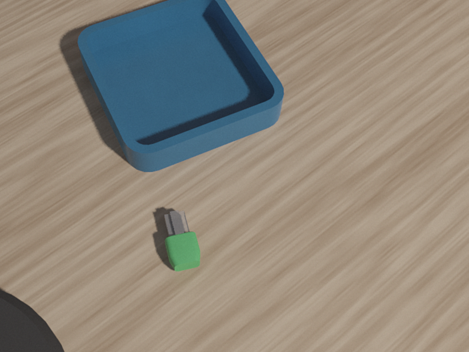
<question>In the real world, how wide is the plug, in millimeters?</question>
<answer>Approximately 17 mm.</answer>
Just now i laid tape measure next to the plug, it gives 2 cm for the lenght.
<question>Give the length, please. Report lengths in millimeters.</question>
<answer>20 mm.</answer>
